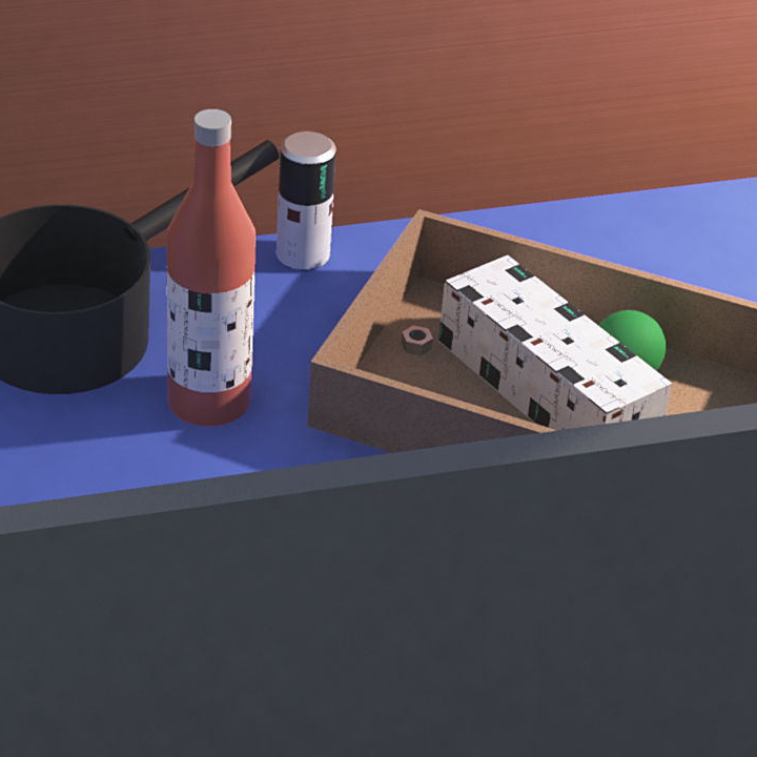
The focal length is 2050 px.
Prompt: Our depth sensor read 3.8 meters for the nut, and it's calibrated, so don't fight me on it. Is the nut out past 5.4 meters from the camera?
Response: no

